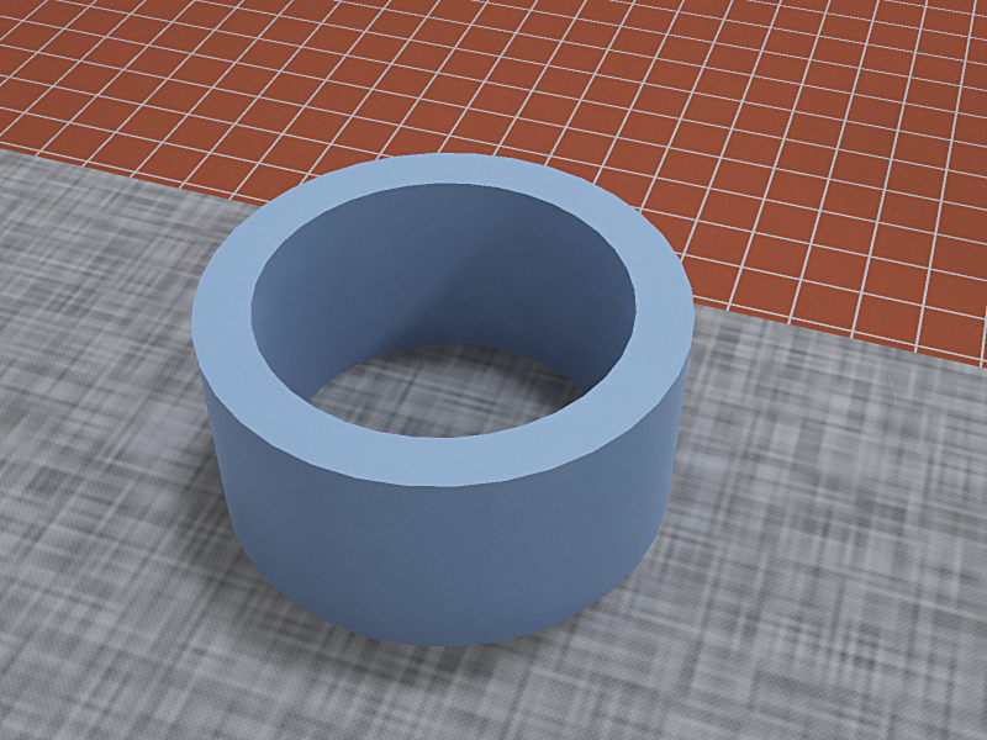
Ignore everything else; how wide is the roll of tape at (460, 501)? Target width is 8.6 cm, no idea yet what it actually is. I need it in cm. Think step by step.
Depth ≈ 25.1 cm
Endpoints: (205, 399), (682, 399)
Apparent size = 682 − 205 = 477 px
Focal length ≈ 1330 px
Real size = depth × apparent size ÷ focal length = 25.1 × 477 ÷ 1330 = 9.0 cm
